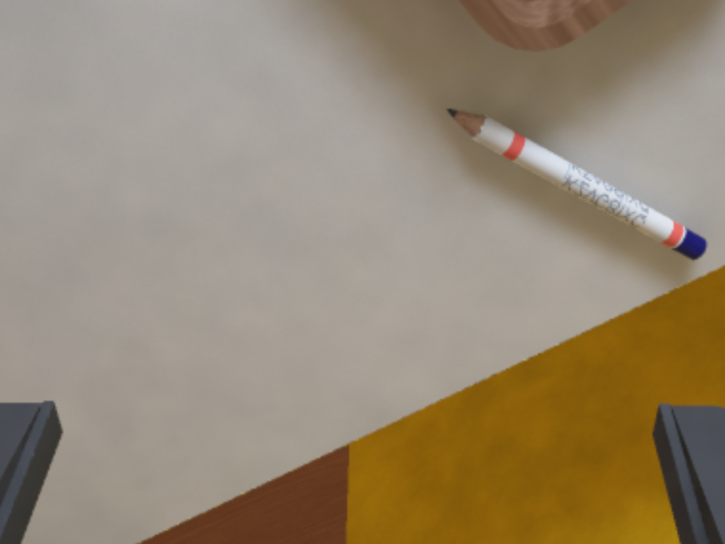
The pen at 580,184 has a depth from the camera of 34 centimeters.
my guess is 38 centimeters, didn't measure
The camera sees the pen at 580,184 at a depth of 34 centimeters.
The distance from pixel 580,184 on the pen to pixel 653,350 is 51.2 centimeters.
